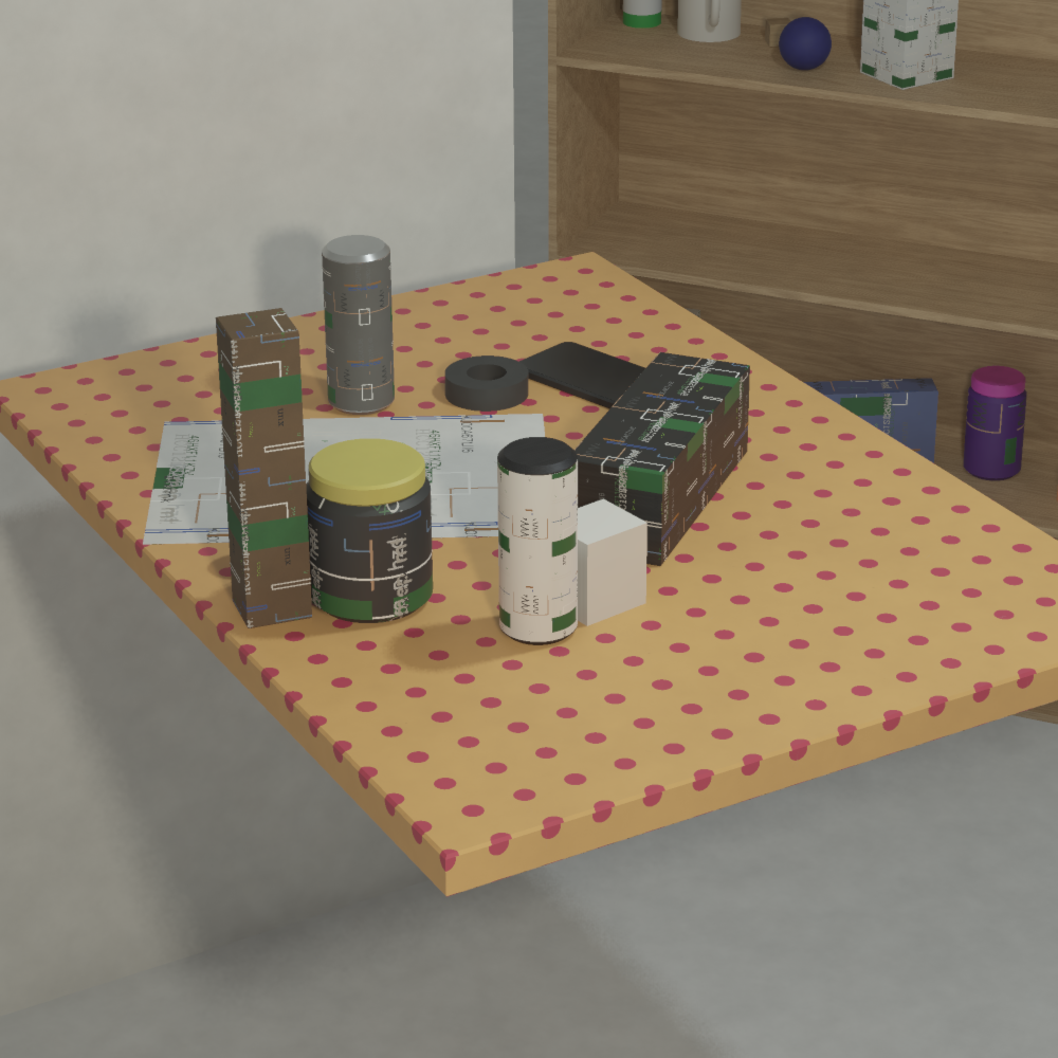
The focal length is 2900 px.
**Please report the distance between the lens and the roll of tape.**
Somewhere near 229 cm.

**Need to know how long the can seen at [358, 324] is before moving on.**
14 cm or so.

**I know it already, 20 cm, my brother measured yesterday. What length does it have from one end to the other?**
20 cm.

